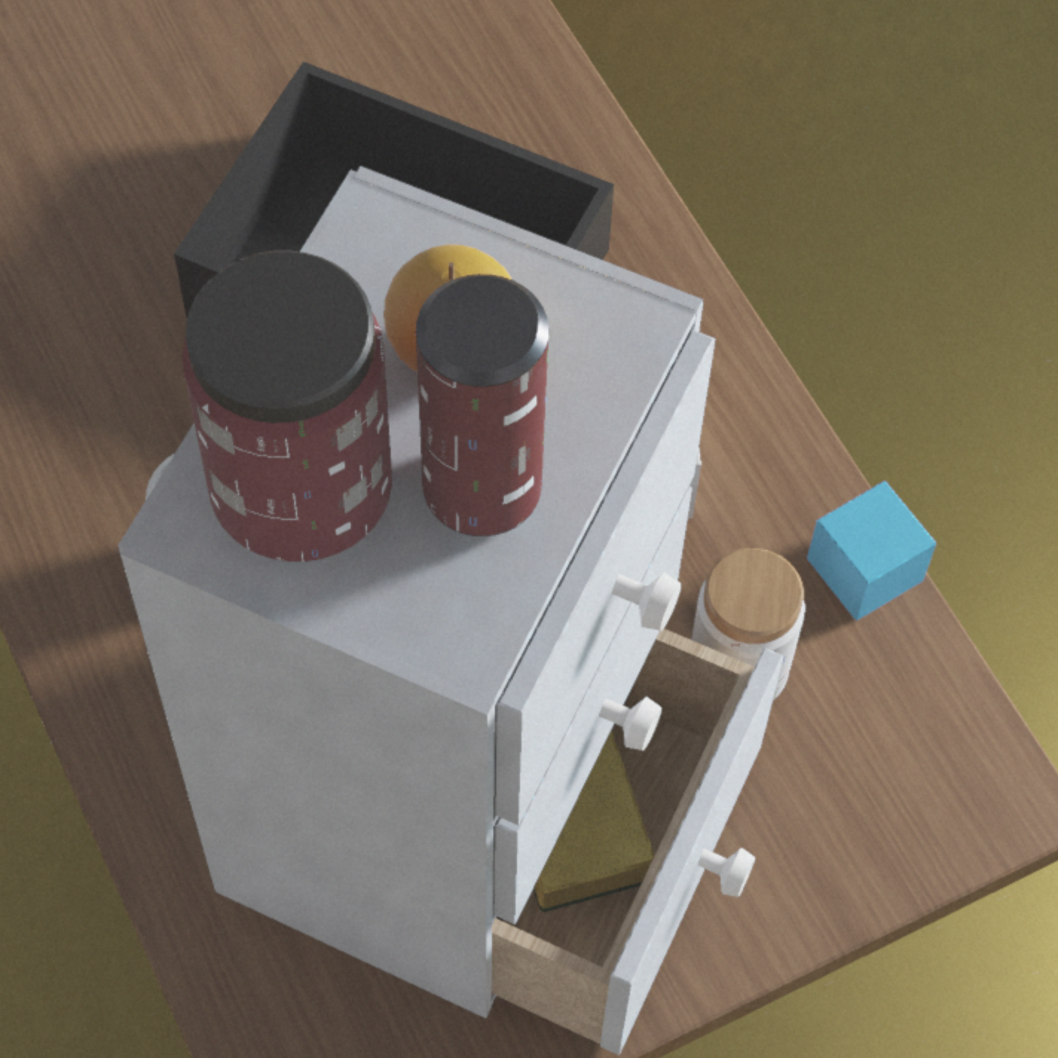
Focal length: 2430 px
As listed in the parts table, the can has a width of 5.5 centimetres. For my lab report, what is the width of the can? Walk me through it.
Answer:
Real size: about 5.5 cm (from the question)
Answer: 5.5 cm
